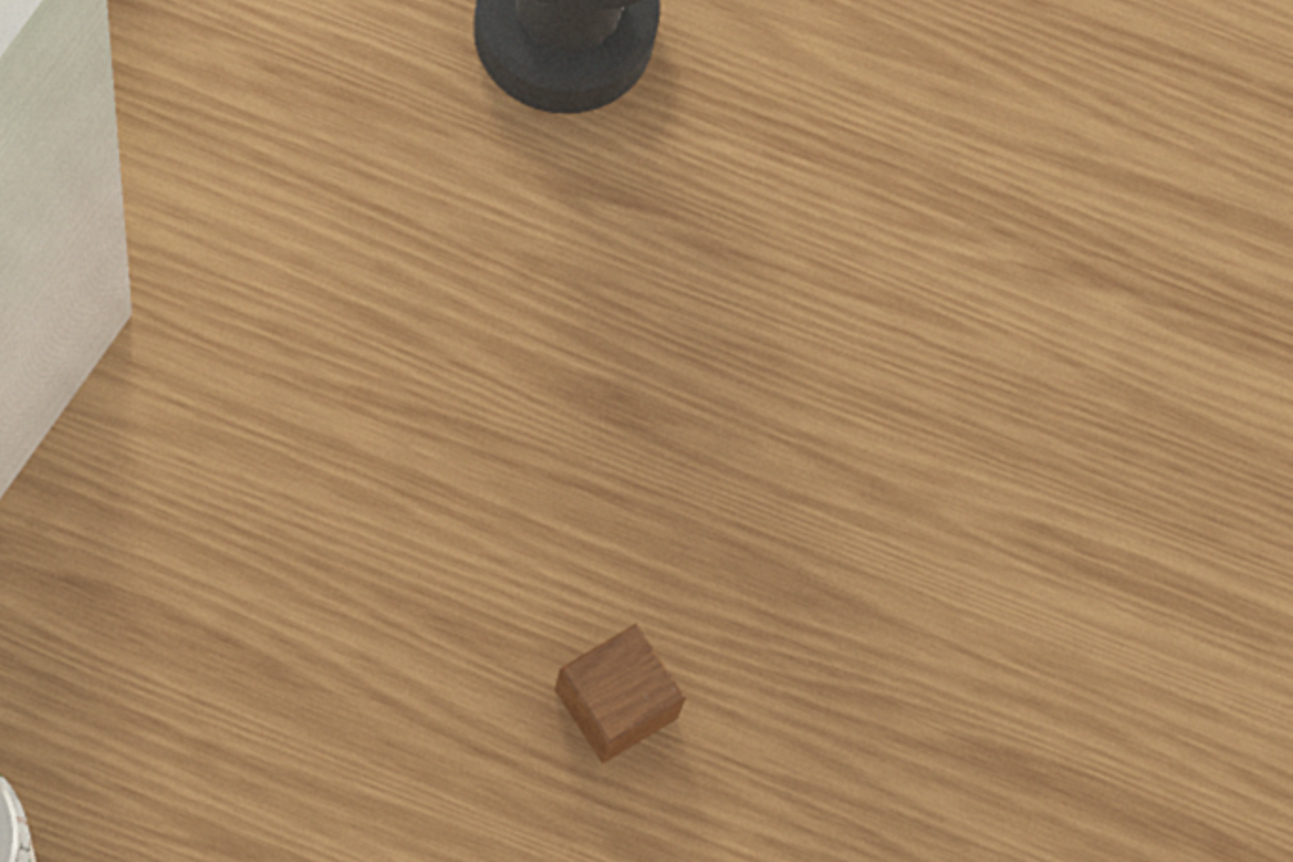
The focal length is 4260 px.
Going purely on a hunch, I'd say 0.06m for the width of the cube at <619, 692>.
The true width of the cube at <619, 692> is 0.04m.
